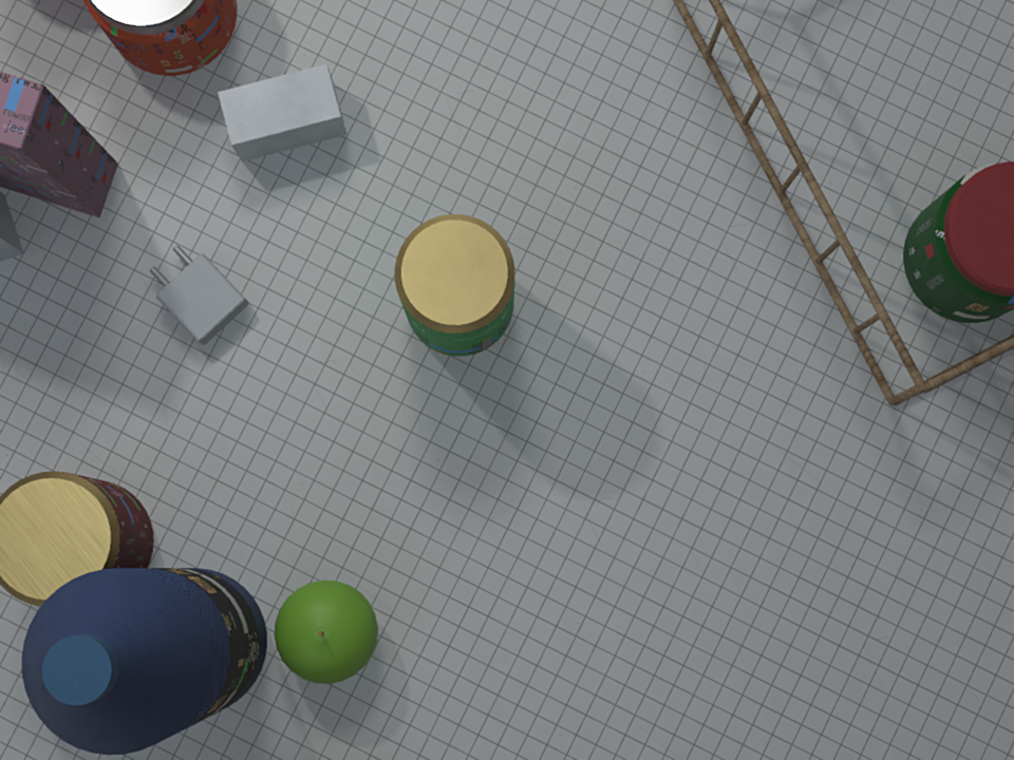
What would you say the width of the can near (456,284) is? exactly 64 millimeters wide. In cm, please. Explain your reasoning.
Physical span = 6.4 cm, as given
There's nothing to calculate: the width is 6.4 cm.
